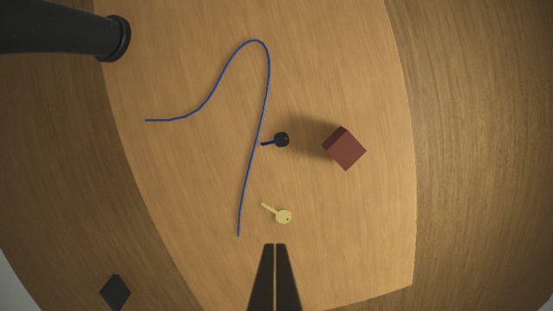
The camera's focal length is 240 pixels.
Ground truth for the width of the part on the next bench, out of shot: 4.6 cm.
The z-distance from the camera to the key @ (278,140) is 37 cm.
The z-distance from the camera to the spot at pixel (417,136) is 110 cm.
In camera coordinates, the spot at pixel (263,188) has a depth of 40 cm.
